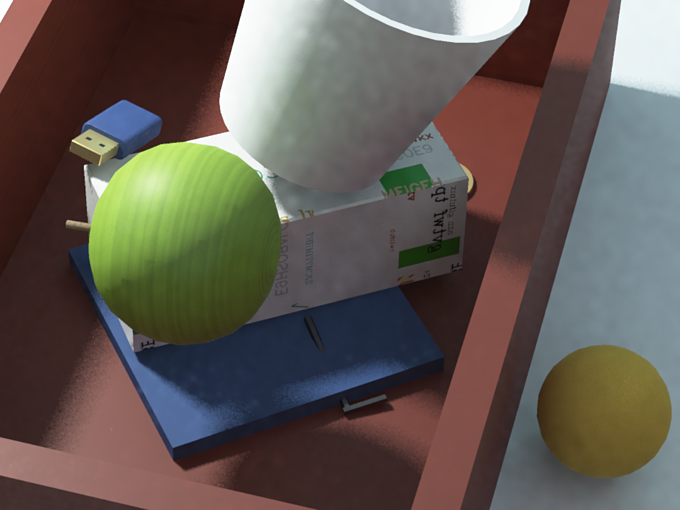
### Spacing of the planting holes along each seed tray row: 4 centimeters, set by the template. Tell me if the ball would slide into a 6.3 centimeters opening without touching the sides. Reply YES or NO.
YES

